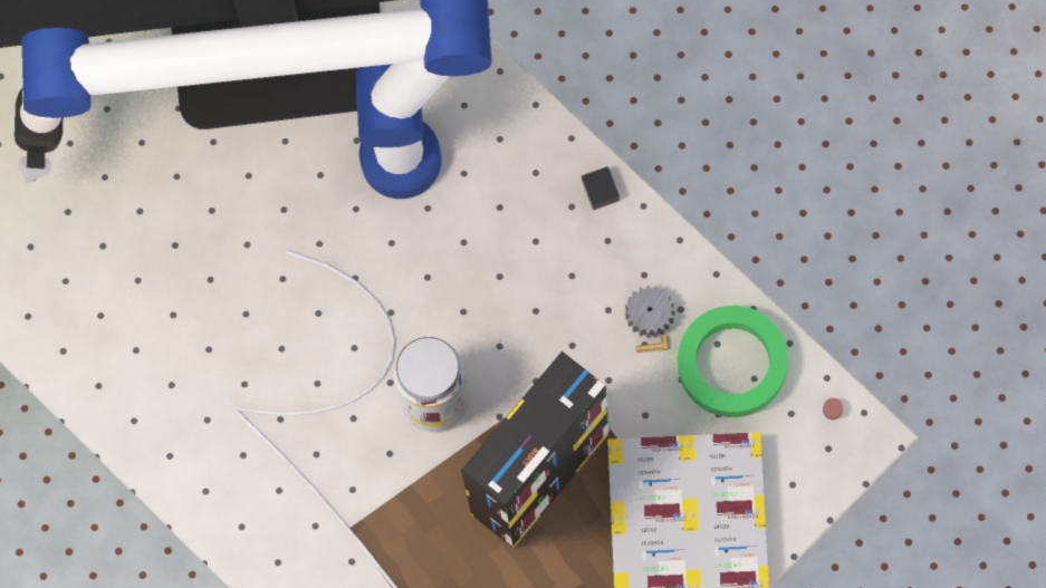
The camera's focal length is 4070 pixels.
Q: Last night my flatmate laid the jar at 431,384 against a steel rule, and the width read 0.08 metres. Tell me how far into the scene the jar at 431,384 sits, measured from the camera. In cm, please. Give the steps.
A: True size ≈ 8.0 cm, as given
Edge pixels: (399, 392), (464, 376)
Size in the image = √((464 − 399)² + (392 − 376)²) = 67 px
Distance from the camera = focal length × true size ÷ size in the image = 4070 × 8.0 ÷ 67 = 486.0 cm
